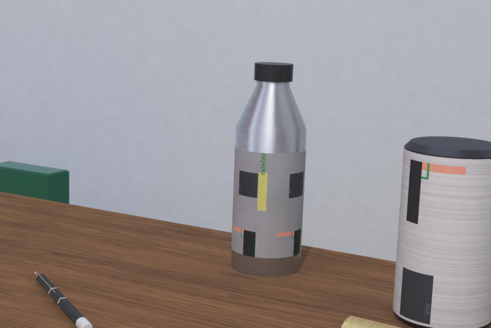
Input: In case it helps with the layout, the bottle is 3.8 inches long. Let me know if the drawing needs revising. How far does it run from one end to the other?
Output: 3.8 inches
